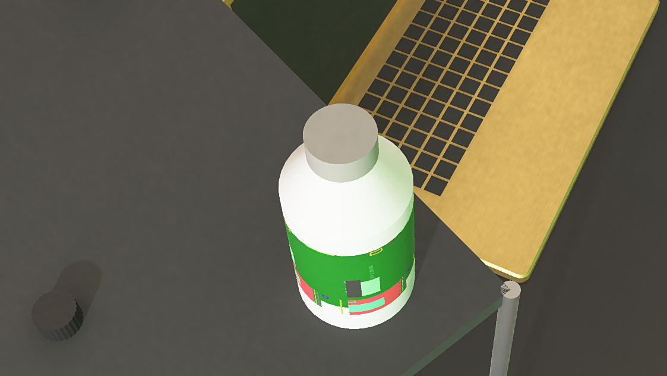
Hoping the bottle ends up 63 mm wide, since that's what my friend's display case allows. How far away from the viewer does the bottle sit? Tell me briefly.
I'd estimate 425 mm.
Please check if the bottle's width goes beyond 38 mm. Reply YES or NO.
YES.
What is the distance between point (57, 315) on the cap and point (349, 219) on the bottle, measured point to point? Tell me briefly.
Around 163 mm, point to point.
